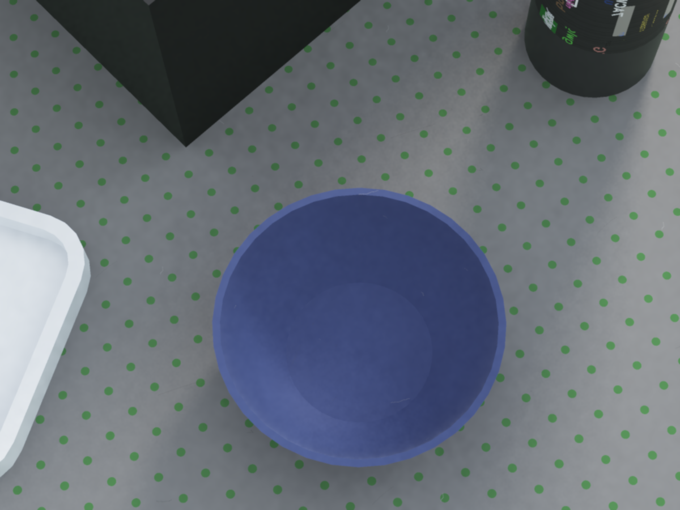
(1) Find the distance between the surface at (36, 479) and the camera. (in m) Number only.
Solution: 0.586
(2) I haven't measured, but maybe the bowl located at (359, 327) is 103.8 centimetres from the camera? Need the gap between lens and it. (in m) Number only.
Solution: 0.603
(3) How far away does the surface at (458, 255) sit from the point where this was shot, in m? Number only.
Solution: 0.584
